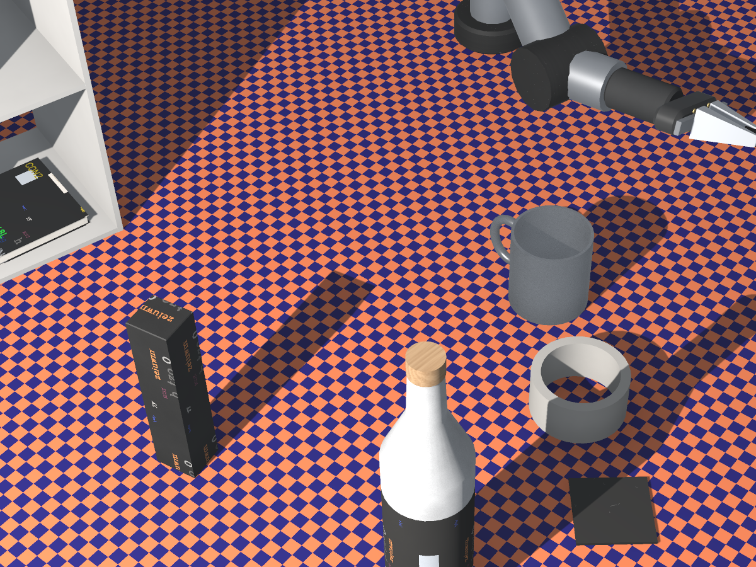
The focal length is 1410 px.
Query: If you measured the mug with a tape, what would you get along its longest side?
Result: 123 millimetres.
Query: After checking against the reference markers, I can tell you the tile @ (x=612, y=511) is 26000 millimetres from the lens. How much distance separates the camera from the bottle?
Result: 1077 millimetres.
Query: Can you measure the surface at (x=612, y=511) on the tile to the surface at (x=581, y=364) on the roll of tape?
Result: 168 millimetres.
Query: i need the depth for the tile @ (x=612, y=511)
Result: That 26000 millimetres doesn't fit this picture. I'd estimate 1288 millimetres.
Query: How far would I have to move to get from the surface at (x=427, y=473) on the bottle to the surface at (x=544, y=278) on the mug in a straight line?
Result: 390 millimetres.
